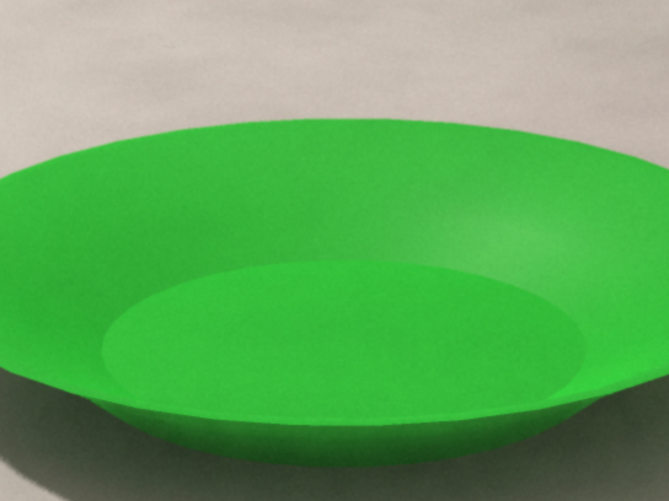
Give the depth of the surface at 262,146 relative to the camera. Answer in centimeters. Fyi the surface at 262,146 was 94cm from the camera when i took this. 94
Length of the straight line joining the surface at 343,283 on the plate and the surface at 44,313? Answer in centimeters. 7
